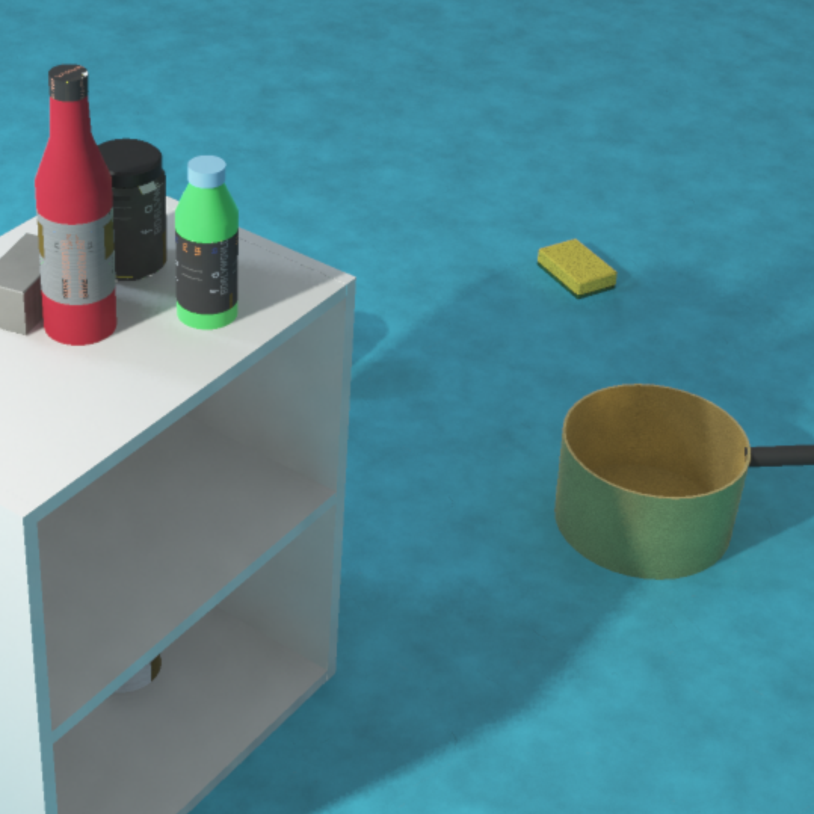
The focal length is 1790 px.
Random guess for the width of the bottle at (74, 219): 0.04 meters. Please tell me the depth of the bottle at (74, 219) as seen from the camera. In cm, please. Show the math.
True span ≈ 6.0 cm
Opposite edges: (36, 206), (113, 202)
Span in pixels = √((113 − 36)² + (206 − 202)²) = 77 px
Distance from the camera = focal length × true span / span in pixels = 1790 × 6.0 / 77 = 139.5 cm
